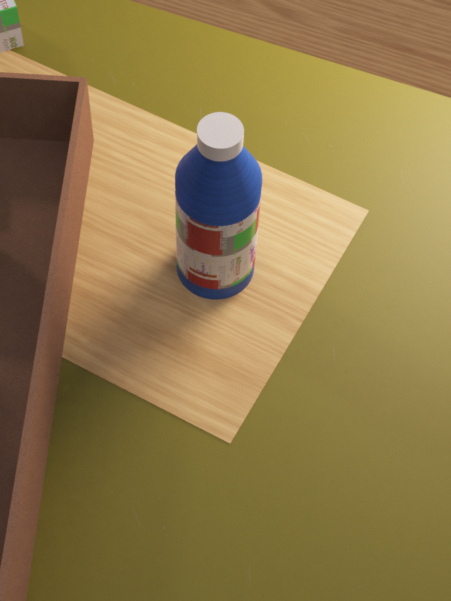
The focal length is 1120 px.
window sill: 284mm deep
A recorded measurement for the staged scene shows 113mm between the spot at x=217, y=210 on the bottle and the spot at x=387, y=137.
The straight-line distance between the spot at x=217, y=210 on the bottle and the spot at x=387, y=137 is 113mm.
